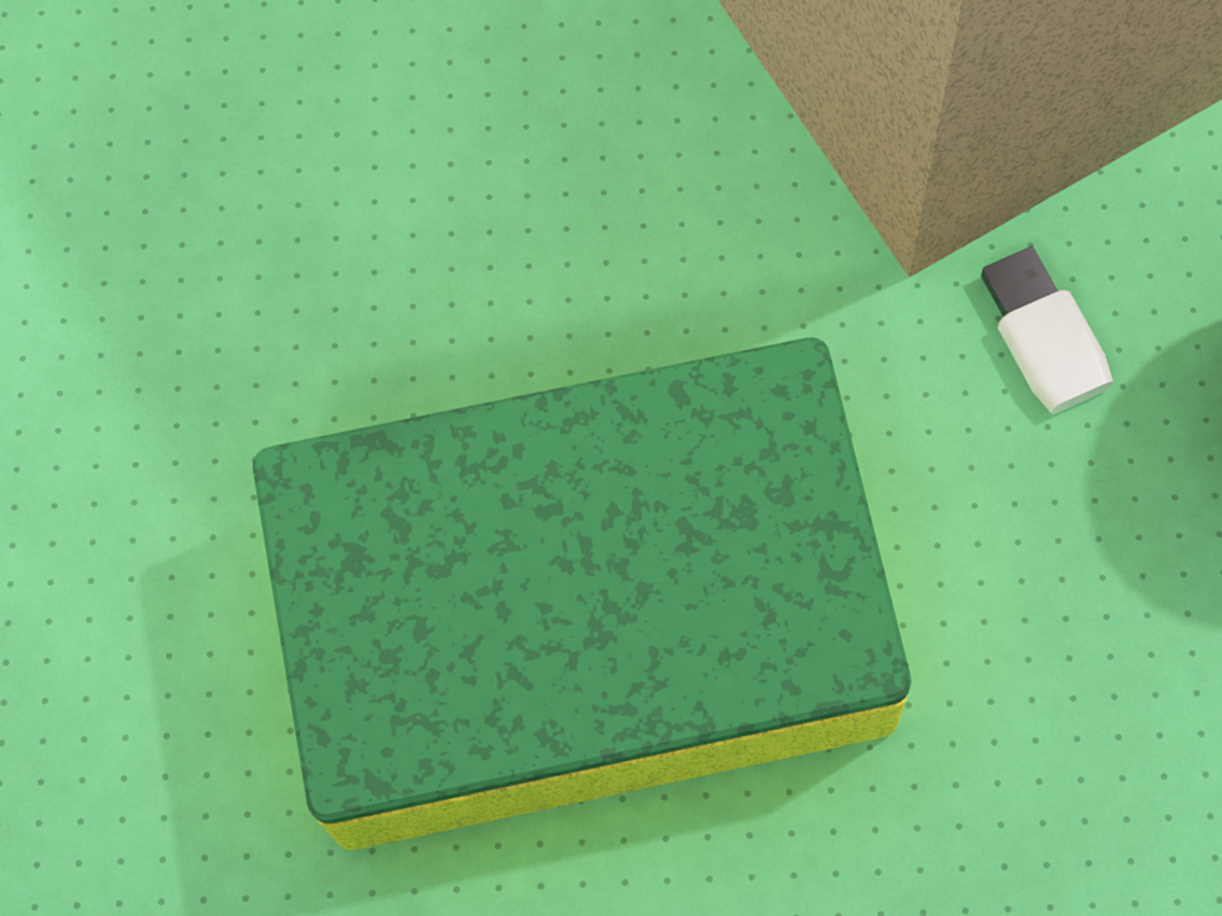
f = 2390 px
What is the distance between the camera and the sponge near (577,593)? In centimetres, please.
I'd estimate 44.8 centimeters.
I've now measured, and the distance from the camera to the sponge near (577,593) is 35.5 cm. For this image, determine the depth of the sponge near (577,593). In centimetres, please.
35.5 centimeters.
